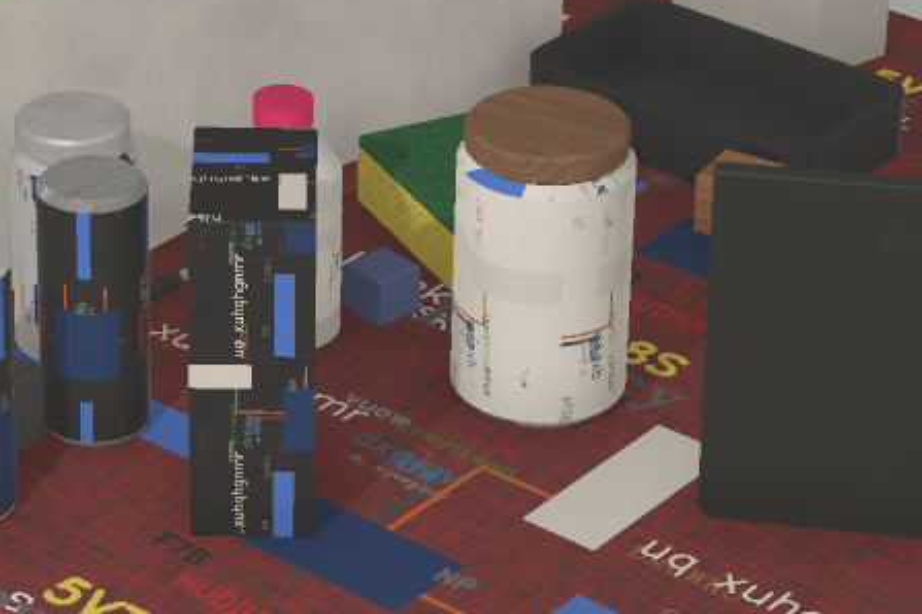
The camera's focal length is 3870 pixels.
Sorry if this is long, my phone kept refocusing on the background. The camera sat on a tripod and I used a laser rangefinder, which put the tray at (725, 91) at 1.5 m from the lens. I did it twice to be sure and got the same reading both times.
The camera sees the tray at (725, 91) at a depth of 1.5 m.
